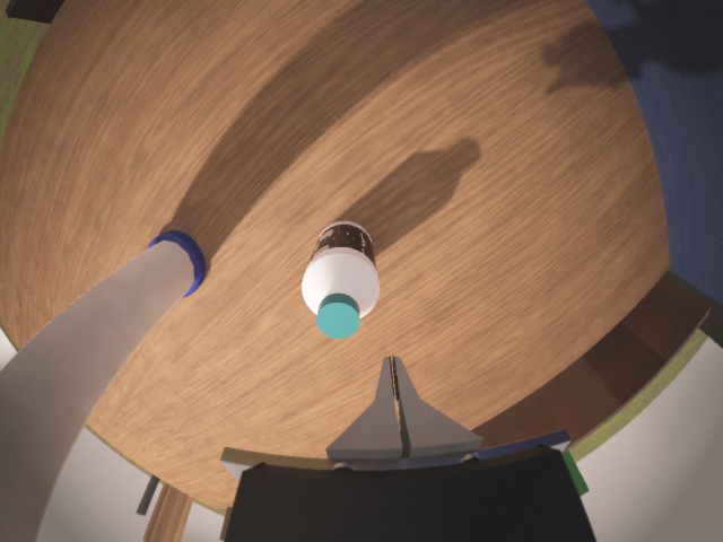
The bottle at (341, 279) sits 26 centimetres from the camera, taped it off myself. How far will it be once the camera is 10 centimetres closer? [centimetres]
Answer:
16 centimetres
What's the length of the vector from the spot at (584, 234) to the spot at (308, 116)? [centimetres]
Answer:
approximately 50 centimetres
